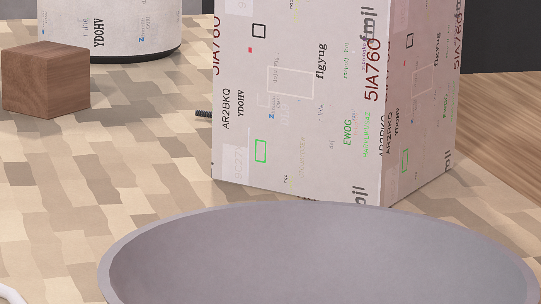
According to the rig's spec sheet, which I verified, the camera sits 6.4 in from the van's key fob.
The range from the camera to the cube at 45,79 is 21.8 in.
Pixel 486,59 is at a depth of 96 in.
